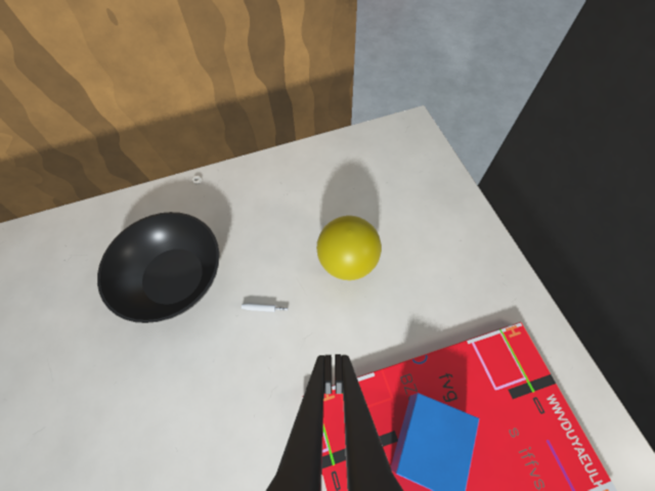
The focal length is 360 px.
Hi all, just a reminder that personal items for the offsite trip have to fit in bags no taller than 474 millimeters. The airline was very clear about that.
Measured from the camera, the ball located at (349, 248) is 345 millimeters away.
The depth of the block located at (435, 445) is 283 millimeters.
